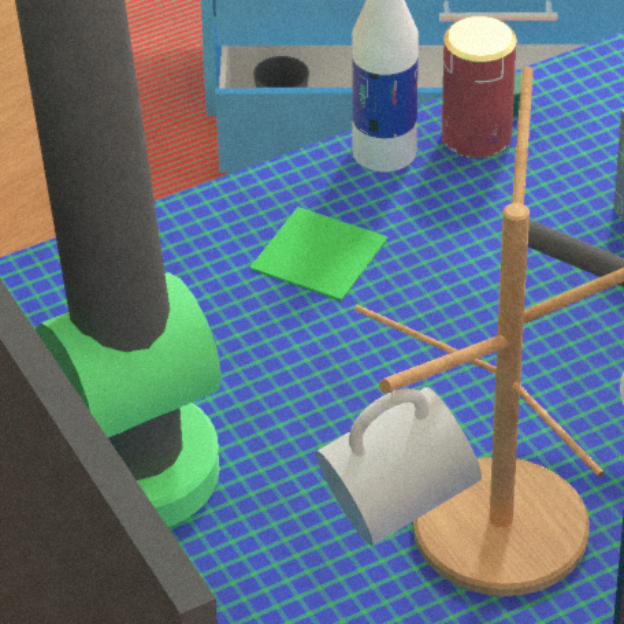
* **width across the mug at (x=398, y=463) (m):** 0.1
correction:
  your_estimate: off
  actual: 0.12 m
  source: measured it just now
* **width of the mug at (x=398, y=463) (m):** 0.12
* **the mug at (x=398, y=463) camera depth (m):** 2.08
